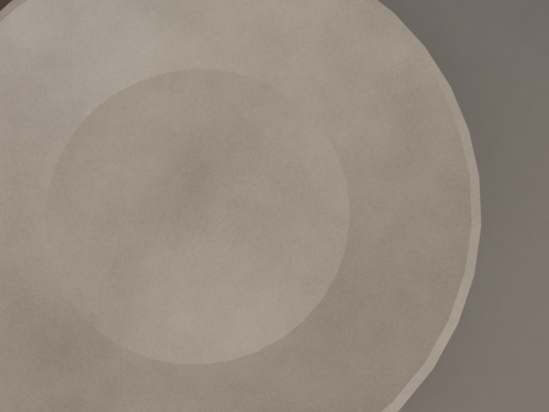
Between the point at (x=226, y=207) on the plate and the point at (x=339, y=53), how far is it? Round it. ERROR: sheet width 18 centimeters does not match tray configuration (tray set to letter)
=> 7 centimeters.
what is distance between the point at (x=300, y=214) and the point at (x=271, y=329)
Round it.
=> 4 centimeters.
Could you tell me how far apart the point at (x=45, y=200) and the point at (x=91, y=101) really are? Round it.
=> 4 centimeters.
